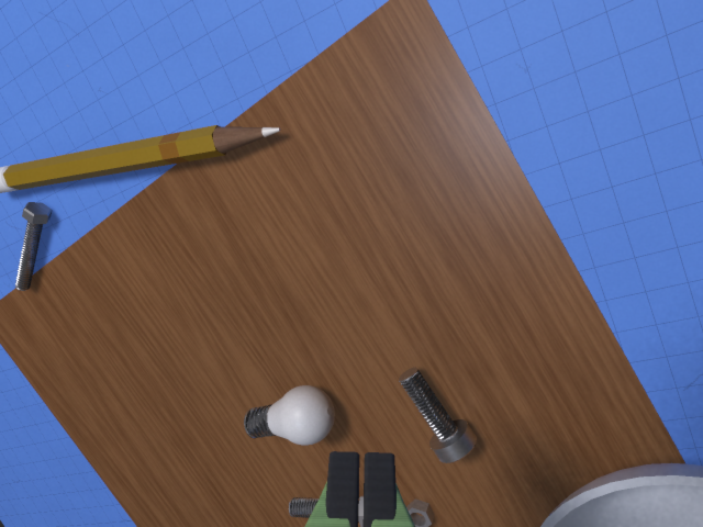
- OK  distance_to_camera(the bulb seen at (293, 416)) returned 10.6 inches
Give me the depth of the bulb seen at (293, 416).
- 10.6 inches
